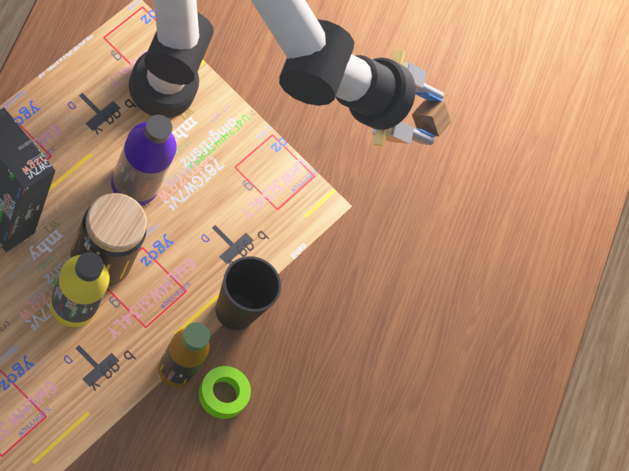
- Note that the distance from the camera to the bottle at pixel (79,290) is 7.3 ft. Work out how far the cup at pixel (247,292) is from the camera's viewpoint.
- 7.8 ft.
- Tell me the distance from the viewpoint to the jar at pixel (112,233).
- It's 7.3 ft away.
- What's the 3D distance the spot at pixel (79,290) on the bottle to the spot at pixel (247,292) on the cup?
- I get 0.8 ft.
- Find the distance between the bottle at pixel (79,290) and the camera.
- The depth is 7.3 ft.
